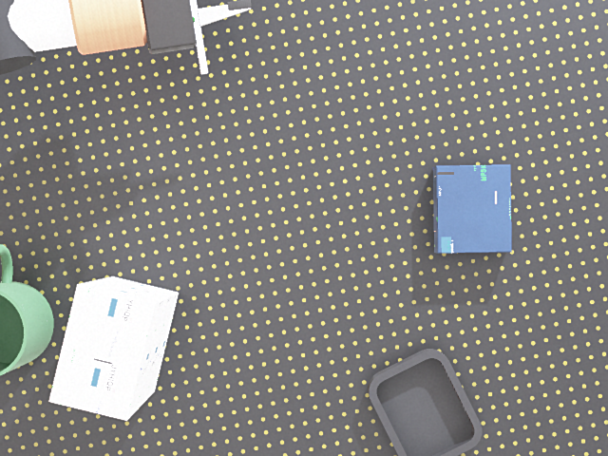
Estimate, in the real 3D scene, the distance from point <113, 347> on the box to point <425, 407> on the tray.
13.1 inches.
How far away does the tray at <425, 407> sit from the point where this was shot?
44.8 inches.
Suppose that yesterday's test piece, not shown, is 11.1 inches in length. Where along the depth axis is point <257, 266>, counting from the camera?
45 inches.
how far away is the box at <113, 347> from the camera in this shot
37.9 inches.
